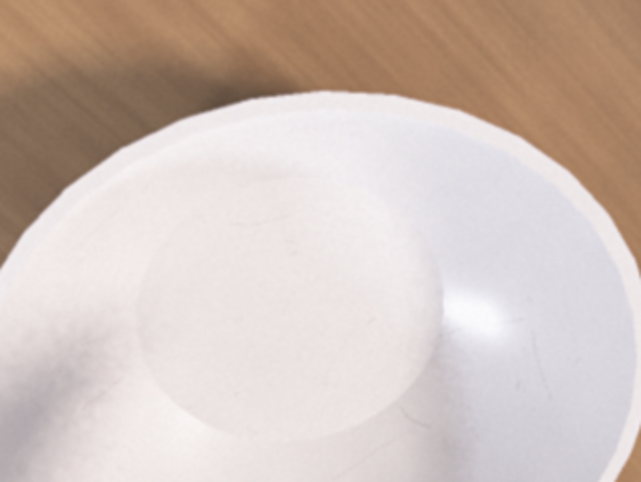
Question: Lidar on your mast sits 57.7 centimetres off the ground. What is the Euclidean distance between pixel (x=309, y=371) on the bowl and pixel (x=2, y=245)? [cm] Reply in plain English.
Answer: Looks like 7.6 centimetres.

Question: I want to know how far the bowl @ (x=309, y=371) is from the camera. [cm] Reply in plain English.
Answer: Around 22.5 centimetres.

